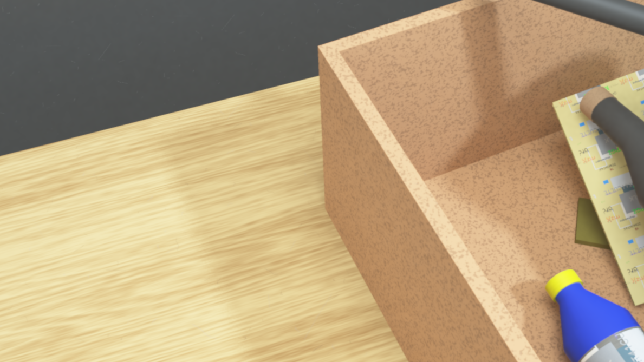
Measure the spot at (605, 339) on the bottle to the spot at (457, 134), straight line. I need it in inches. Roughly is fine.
10

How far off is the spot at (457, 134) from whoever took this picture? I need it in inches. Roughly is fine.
32

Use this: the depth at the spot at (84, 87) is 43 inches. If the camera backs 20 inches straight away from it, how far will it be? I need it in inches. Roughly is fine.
63

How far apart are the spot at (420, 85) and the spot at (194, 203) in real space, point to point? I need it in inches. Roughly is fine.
10

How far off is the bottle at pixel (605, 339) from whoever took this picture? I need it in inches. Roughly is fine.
26

